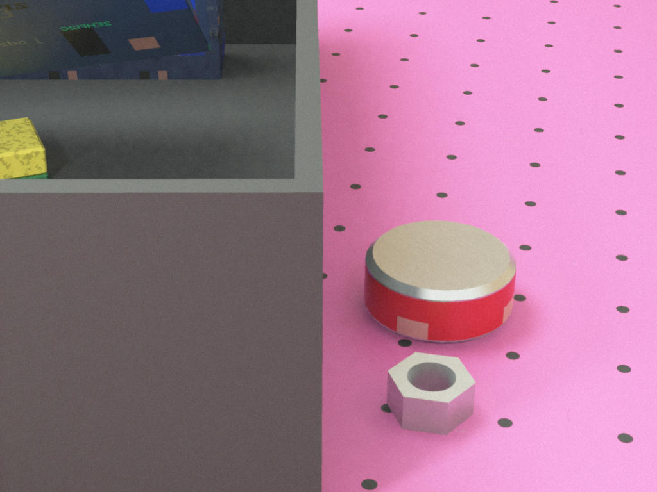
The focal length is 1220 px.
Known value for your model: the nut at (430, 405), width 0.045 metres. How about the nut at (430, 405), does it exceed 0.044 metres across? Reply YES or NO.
YES
